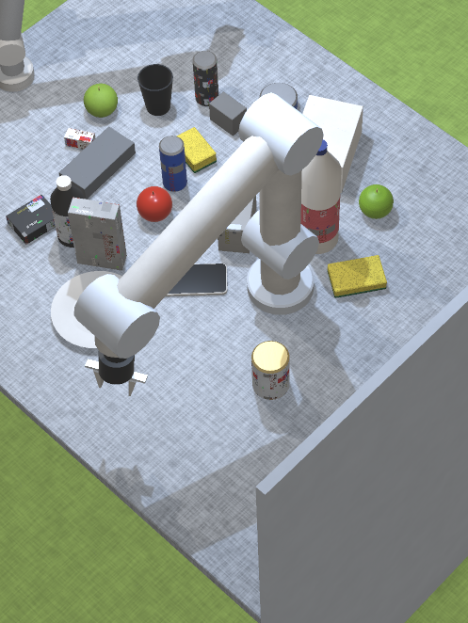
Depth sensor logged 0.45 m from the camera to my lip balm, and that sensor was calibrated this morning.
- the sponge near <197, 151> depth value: 3.54 m
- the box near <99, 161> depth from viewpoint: 3.52 m
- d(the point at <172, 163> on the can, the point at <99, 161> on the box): 0.19 m
